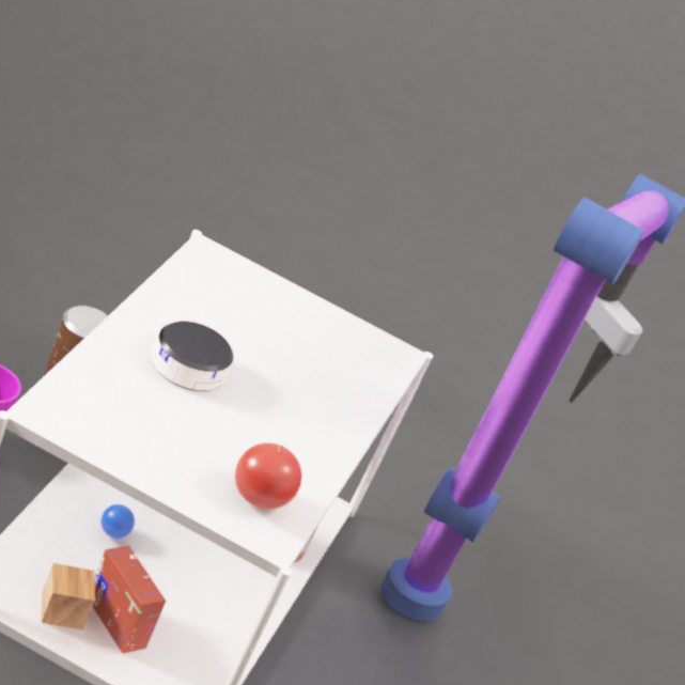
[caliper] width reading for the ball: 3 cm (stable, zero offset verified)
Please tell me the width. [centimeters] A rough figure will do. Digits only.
3
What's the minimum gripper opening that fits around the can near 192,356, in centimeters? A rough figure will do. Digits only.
6
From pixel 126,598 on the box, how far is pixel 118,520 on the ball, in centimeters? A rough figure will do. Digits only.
12
